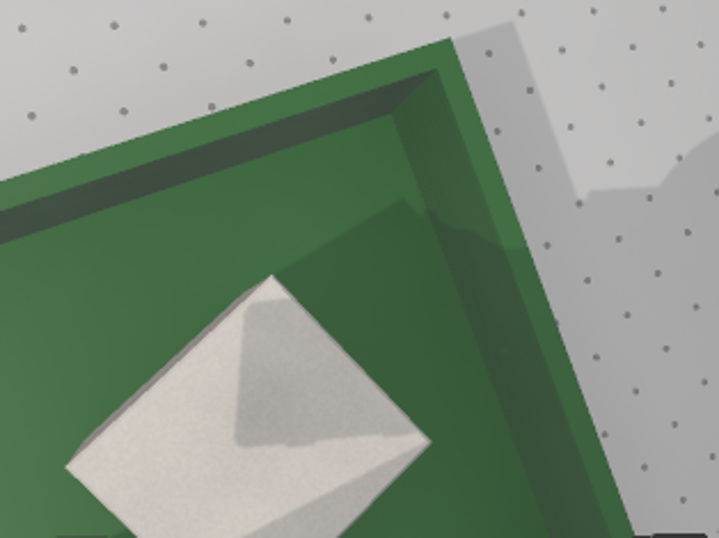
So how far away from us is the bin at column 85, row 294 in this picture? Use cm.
27.8 cm

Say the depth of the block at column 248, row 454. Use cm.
21.1 cm

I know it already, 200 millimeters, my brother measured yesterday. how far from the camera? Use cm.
20 cm

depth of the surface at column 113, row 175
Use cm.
22.2 cm

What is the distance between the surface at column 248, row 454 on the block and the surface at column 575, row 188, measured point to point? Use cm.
13 cm

